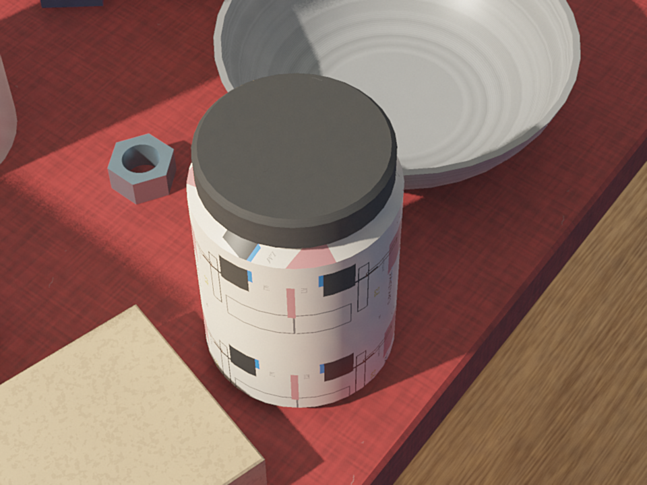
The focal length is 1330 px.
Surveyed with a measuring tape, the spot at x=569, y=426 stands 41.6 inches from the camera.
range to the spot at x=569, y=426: 41.6 inches
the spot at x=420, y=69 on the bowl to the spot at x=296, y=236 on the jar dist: 6.5 inches
